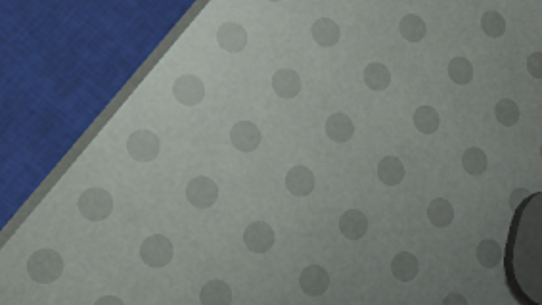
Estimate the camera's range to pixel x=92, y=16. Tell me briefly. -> Its depth is about 96.3 centimeters.
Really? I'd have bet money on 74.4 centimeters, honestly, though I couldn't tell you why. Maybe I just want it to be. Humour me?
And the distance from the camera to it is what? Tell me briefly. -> It's roughly 96.3 centimeters from the lens.
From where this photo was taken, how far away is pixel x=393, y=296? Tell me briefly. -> It's about 17.7 centimeters away.
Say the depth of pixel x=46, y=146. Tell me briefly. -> It's about 93.1 centimeters away.
